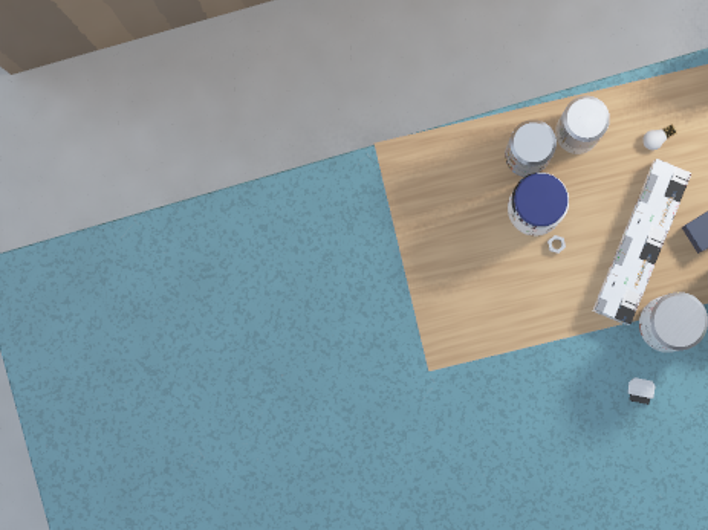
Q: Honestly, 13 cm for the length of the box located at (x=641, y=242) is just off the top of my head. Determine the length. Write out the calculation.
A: Depth ≈ 243.1 cm
Edge pixels: (611, 318), (673, 165)
Size in pixels = sqrt((673 - 611)^2 + (318 - 165)^2) = 165 px
Focal length ≈ 2070 px
True size = depth * size in pixels / focal length = 243.1 * 165 / 2070 = 19.4 cm
